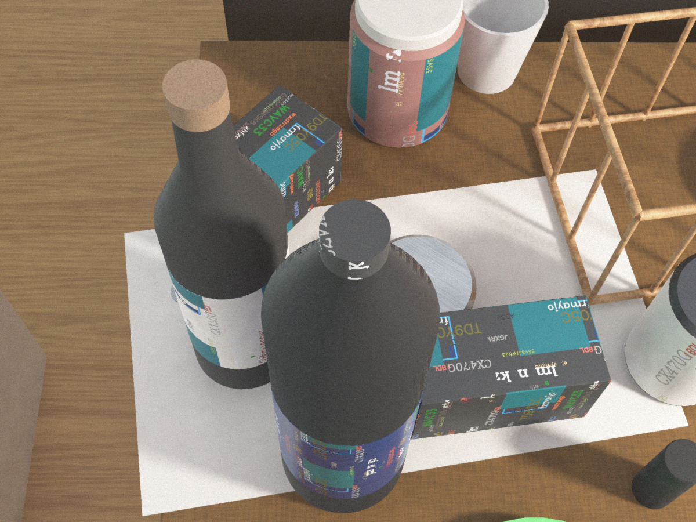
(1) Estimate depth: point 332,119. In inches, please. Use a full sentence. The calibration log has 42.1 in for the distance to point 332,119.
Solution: The distance between the lens and point 332,119 is 42.1 in.
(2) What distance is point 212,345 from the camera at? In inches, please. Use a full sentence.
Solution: The distance from the camera to point 212,345 is 32.3 in.
